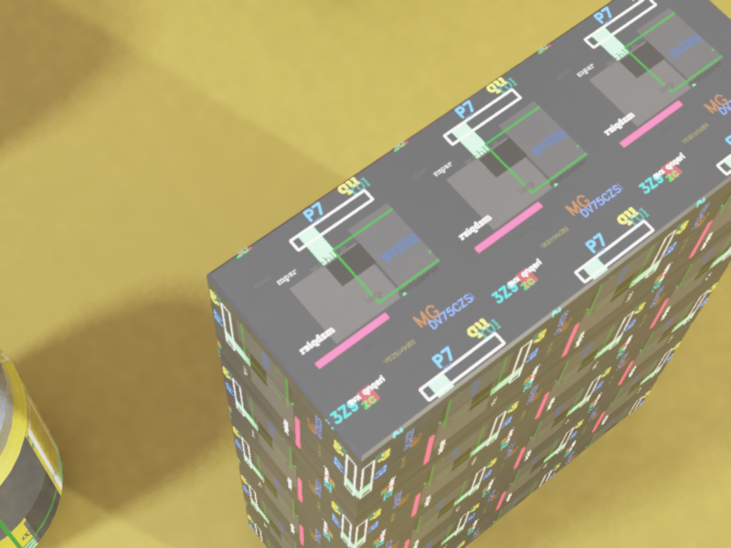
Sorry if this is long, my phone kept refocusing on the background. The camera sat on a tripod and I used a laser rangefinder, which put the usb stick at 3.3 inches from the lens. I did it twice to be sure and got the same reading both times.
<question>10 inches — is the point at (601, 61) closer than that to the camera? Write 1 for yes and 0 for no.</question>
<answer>0</answer>
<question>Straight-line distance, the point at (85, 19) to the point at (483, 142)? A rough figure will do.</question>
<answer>The distance is about 14 inches.</answer>
